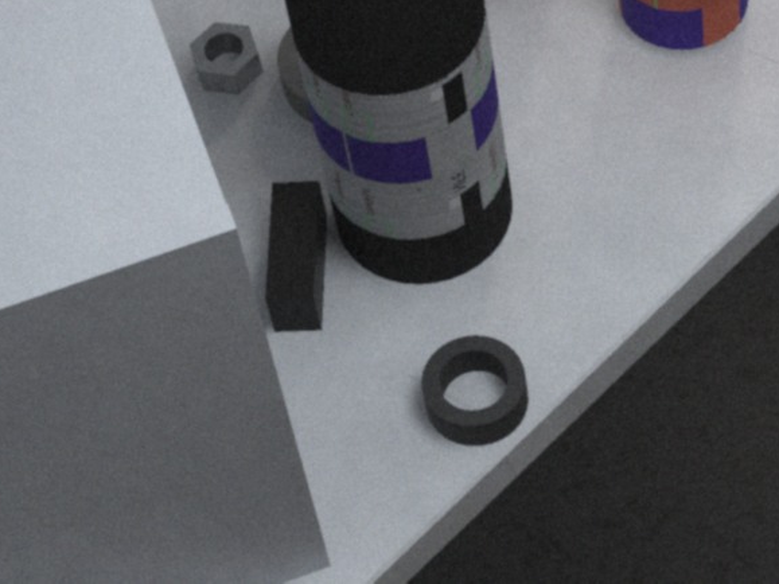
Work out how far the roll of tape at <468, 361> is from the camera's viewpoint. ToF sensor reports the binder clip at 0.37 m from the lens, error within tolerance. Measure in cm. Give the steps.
Physical span: about 4.8 cm
Edges: (424, 401), (525, 380)
Apparent span = sqrt((525 - 424)^2 + (401 - 380)^2) = 103 px
Focal length: about 2870 px
Depth = focal length * physical span / apparent span = 2870 * 4.8 / 103 = 133.7 cm
